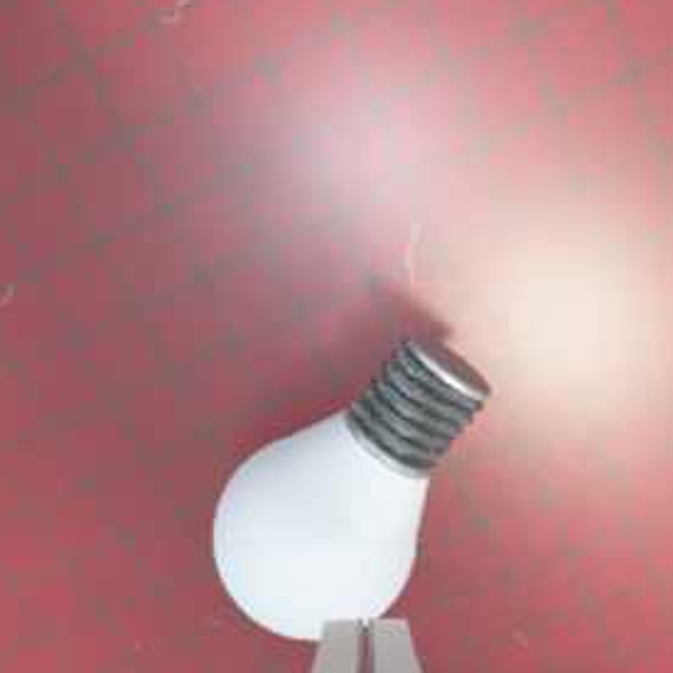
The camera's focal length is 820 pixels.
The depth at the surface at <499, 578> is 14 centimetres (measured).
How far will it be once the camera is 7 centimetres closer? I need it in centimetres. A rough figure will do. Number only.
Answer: 7
